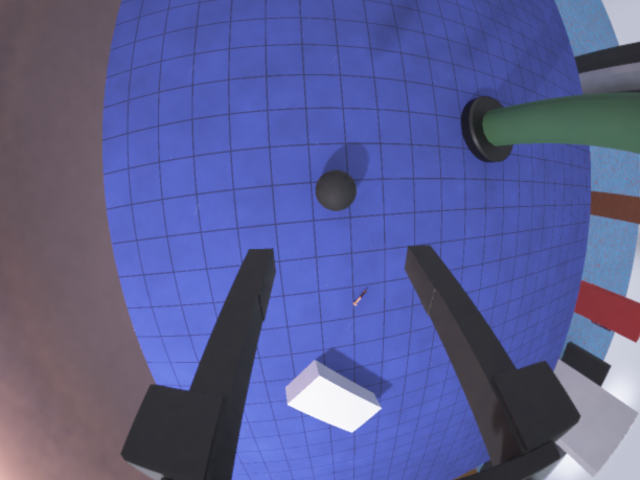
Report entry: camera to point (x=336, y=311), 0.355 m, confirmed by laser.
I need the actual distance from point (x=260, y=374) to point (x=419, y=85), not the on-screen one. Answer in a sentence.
I get 0.477 m.
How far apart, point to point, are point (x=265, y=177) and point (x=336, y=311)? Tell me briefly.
0.198 m
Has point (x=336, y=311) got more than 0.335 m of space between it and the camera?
yes
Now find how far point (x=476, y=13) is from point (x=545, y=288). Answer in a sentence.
I get 0.588 m.
